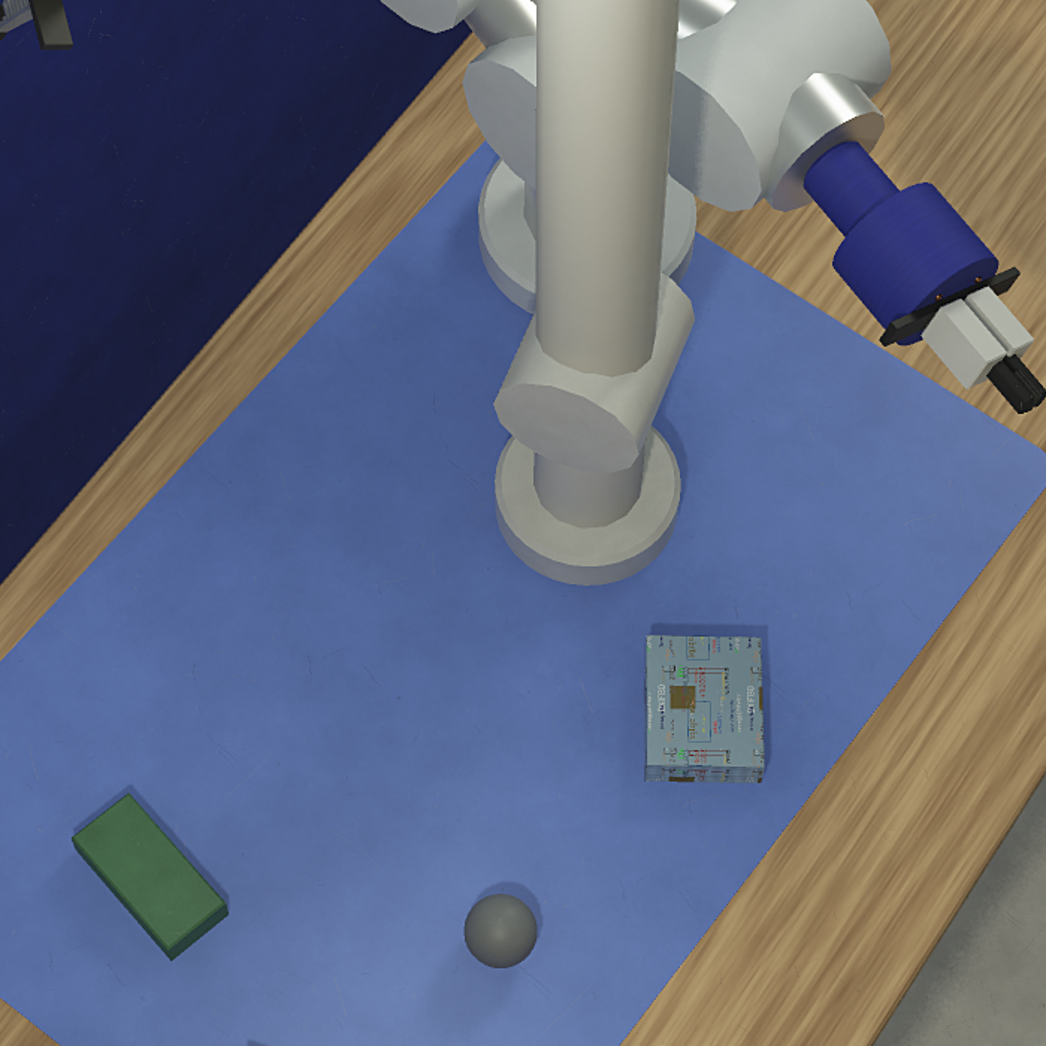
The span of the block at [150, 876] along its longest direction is 0.1 m.
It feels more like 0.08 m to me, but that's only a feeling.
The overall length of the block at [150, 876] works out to 0.1 m.
